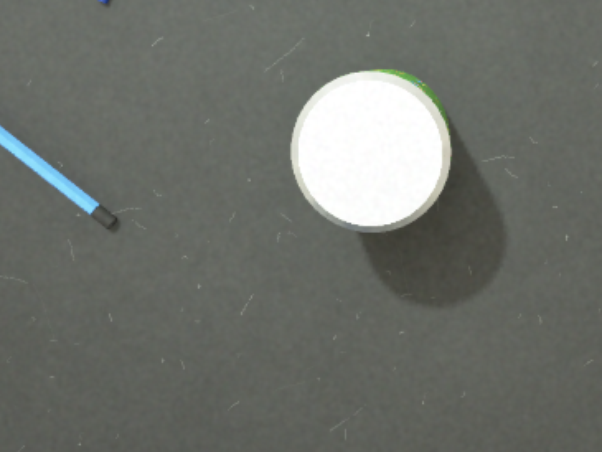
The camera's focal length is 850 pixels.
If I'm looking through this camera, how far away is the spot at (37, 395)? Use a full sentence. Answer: The distance from the camera to the spot at (37, 395) is 56.5 cm.
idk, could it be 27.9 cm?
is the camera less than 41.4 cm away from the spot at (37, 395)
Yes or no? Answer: no
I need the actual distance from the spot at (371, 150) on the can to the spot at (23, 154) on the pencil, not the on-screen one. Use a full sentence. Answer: The distance from the spot at (371, 150) on the can to the spot at (23, 154) on the pencil is 23.6 cm.
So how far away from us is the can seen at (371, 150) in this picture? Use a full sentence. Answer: The scene depth at the can seen at (371, 150) is 39 cm.
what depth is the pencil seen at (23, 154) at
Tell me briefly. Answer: The depth of the pencil seen at (23, 154) is 52.6 cm.
